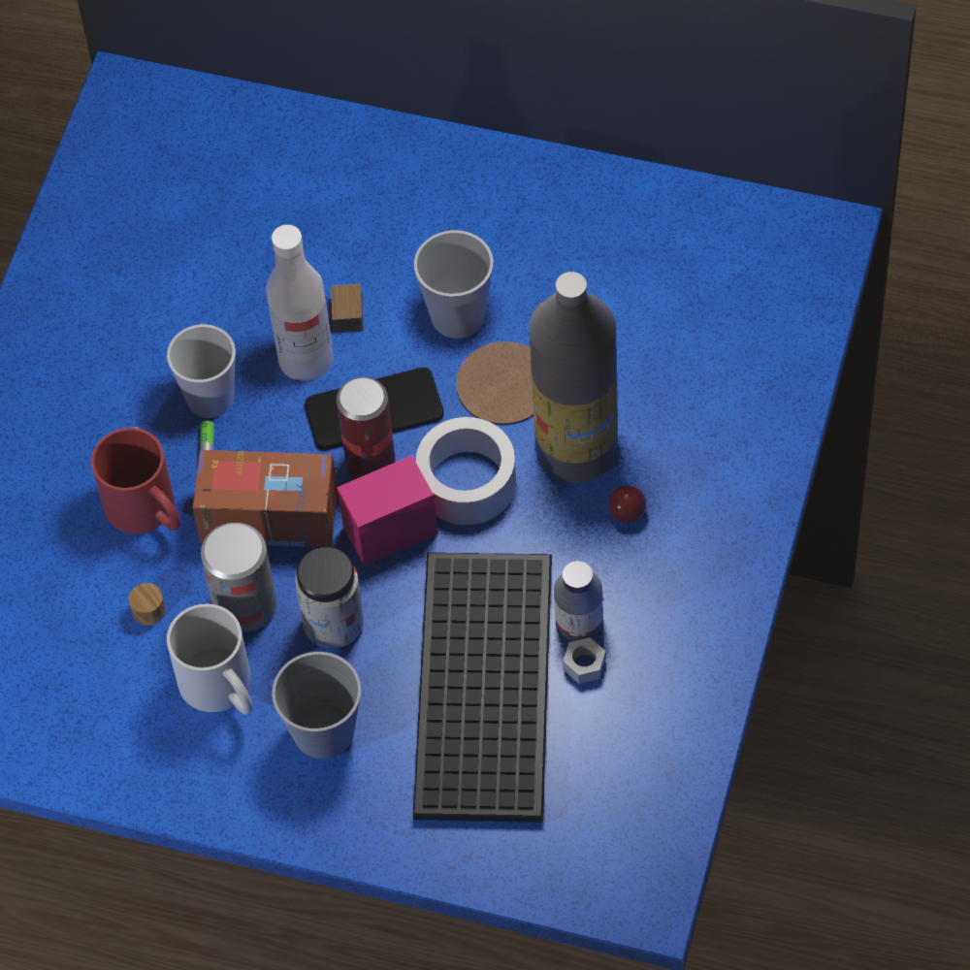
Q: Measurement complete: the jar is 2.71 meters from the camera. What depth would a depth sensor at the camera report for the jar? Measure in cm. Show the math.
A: Distance: about 271.0 cm (your figure)
No estimate is needed, so the answer is 271.0 cm.
